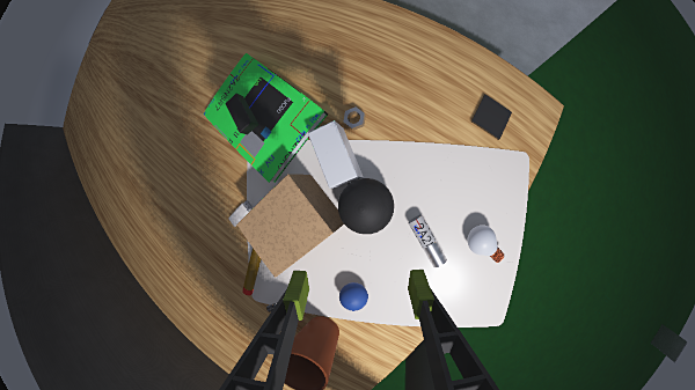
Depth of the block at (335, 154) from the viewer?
27.7 cm
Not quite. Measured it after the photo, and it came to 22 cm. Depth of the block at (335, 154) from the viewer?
22 cm
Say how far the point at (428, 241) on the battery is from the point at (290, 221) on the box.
13.3 cm
